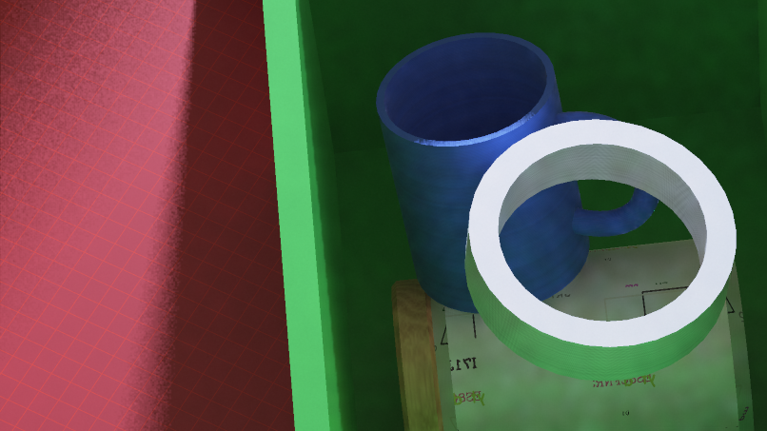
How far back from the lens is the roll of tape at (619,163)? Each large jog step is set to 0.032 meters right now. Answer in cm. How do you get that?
Real size ≈ 9.7 cm
Edge pixels: (468, 223), (730, 277)
Size in the image = √((730 - 468)² + (277 - 223)²) = 268 px
Focal length ≈ 4780 px
Distance = focal length · real size / size in the image = 4780 · 9.7 / 268 = 173.0 cm
